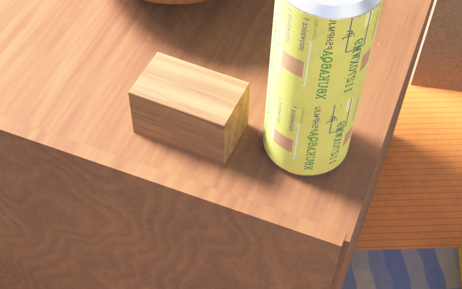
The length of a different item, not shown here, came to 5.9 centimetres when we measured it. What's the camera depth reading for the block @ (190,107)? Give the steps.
Physical size ~ 7.6 cm
Edge pixels: (132, 85), (245, 127)
Size in pixels = sqrt((245 - 132)**2 + (127 - 85)**2) = 121 px
Focal length ~ 730 px
Distance from the camera = focal length * physical size / size in pixels = 730 * 7.6 / 121 = 45.9 cm
